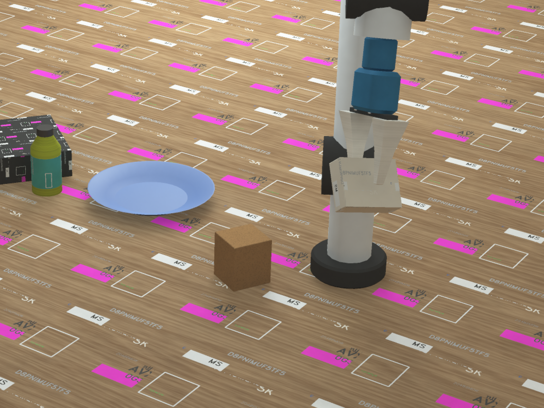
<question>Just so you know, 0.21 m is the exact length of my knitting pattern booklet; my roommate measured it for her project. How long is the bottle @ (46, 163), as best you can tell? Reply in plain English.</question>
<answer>Somewhere around 0.13 m.</answer>
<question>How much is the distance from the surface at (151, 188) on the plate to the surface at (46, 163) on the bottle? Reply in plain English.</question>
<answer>Looks like 0.2 m.</answer>
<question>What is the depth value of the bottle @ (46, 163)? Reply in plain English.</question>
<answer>The bottle @ (46, 163) sits about 2.52 m away.</answer>
